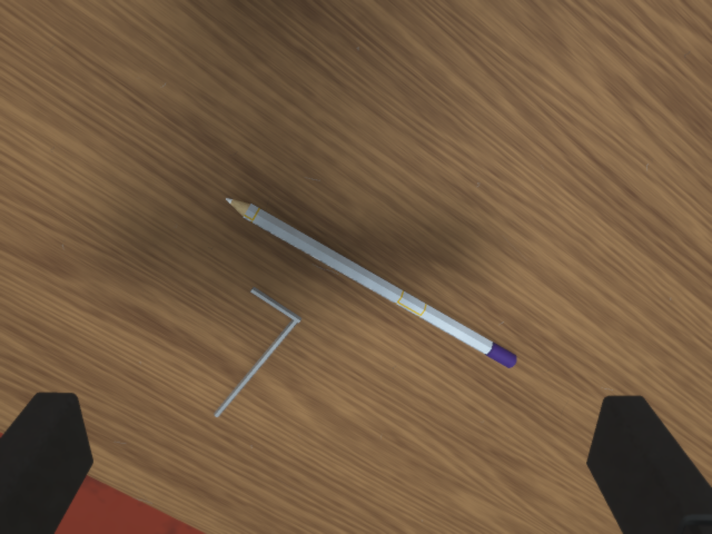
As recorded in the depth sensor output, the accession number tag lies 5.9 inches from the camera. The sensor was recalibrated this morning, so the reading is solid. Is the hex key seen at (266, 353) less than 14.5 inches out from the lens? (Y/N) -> Y
